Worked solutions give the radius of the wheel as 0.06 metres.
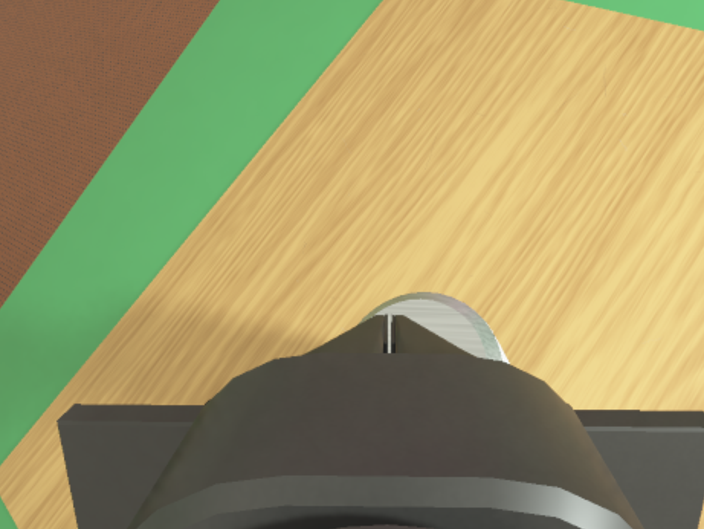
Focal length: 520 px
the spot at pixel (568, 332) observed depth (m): 0.27
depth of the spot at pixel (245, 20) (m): 0.5
